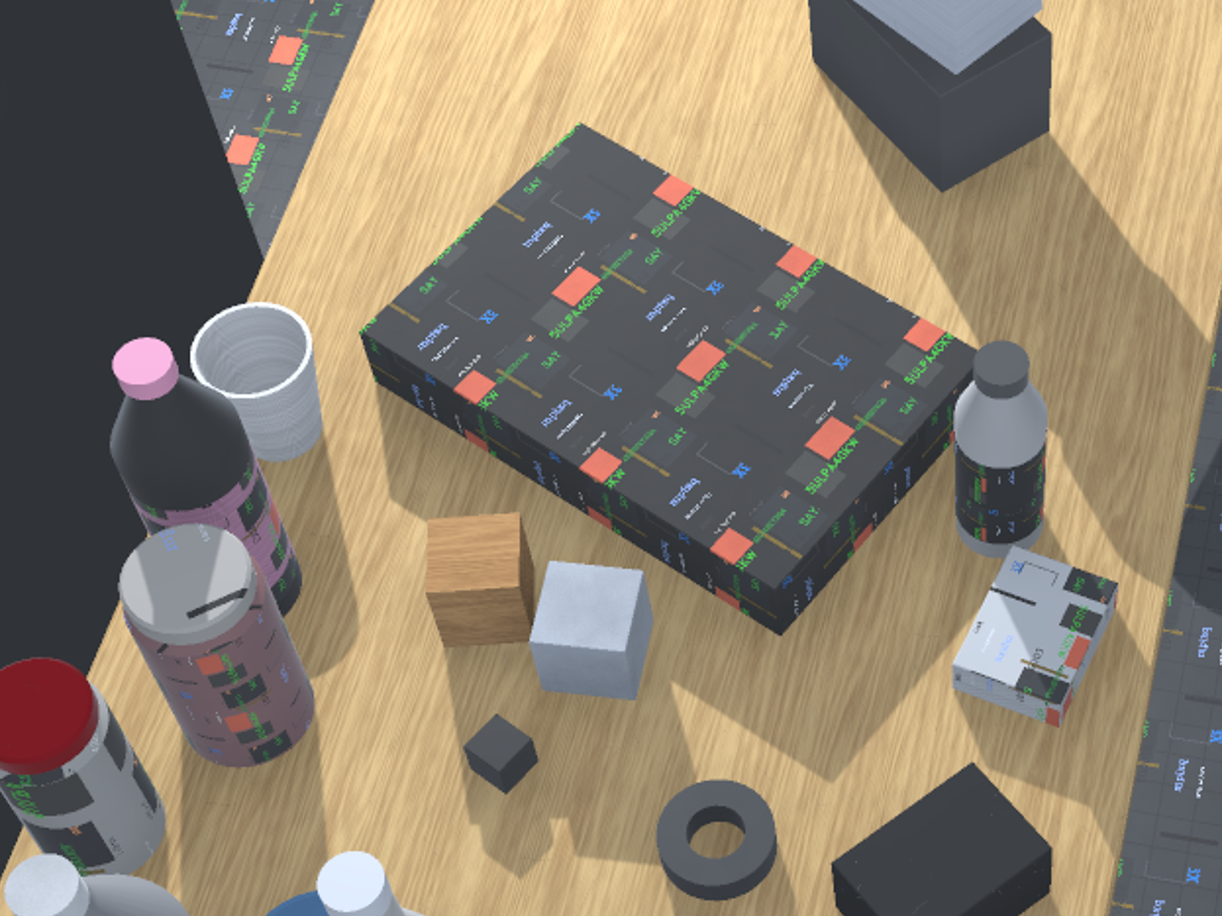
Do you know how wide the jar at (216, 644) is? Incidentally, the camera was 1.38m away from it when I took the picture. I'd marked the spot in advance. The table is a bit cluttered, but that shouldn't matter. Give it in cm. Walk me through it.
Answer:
Distance ≈ 138.0 cm (from the question)
Endpoints: (154, 676), (279, 614)
Span in the image = √((279 - 154)² + (676 - 614)²) = 140 px
Focal length ≈ 2650 px
Physical span = distance · span in the image / focal length = 138.0 · 140 / 2650 = 7.3 cm
